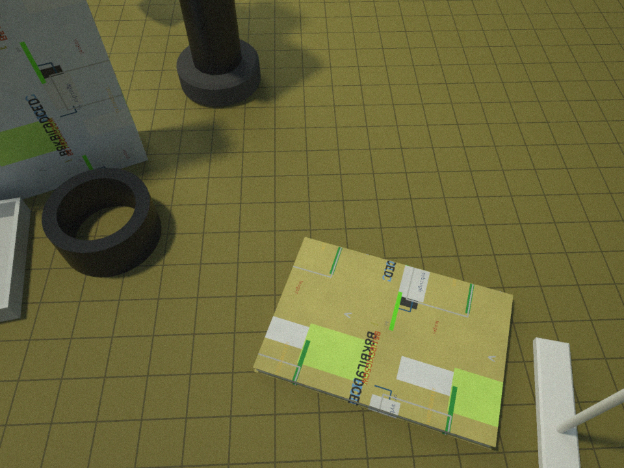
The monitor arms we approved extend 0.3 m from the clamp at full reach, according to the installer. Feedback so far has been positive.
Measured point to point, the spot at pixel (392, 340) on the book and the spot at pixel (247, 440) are 0.153 m apart.
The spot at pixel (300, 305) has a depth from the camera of 0.478 m.
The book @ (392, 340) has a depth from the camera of 0.459 m.
